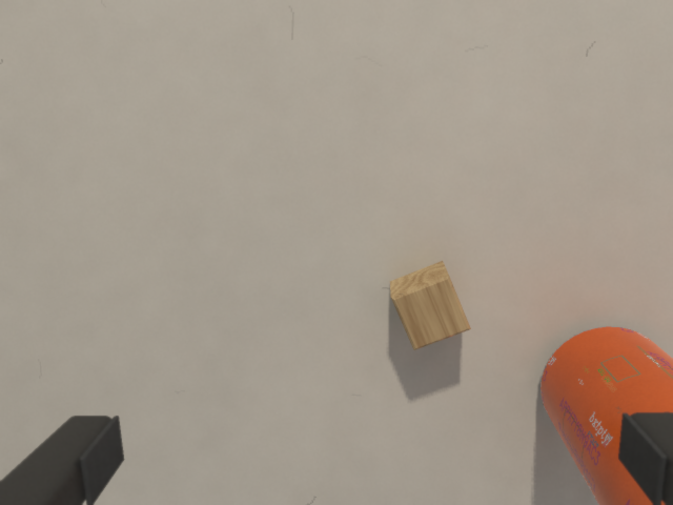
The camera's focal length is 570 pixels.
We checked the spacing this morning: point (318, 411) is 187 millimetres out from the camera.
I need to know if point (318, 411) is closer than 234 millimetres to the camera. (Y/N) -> Y
